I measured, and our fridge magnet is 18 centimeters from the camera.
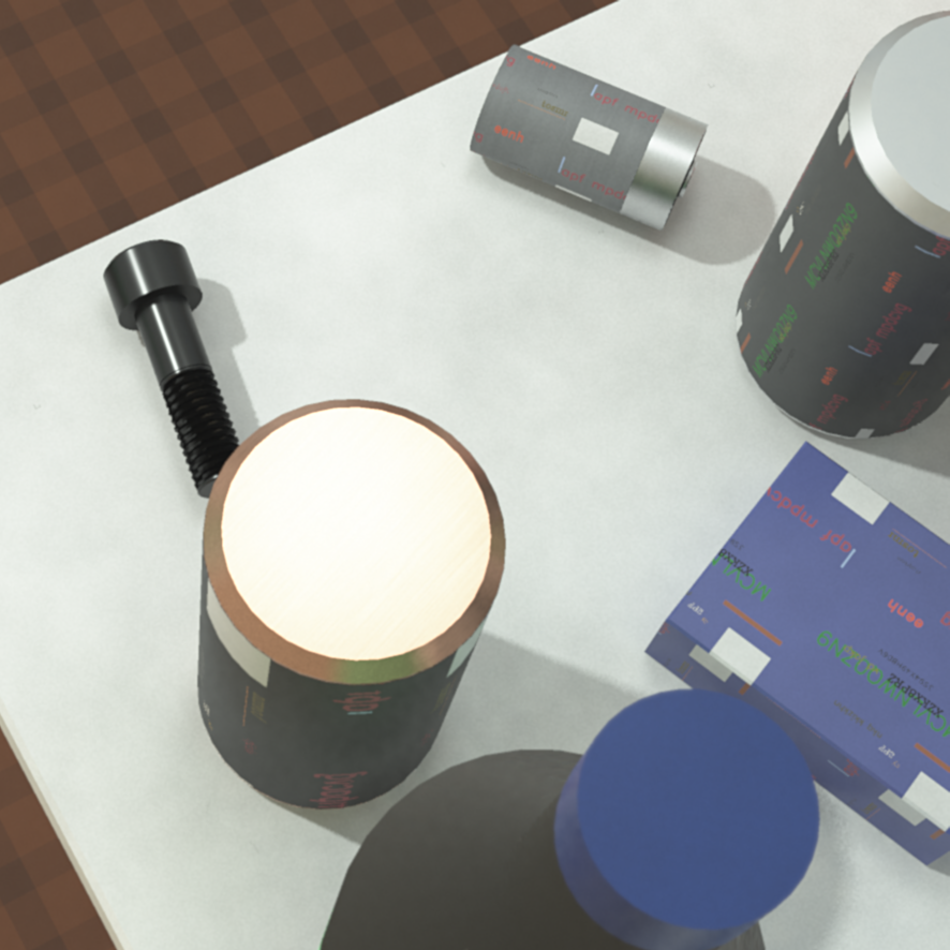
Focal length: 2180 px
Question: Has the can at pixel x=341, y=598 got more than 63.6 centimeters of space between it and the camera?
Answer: no

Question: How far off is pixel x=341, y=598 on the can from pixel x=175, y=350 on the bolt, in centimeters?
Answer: They're about 15.2 centimeters apart.

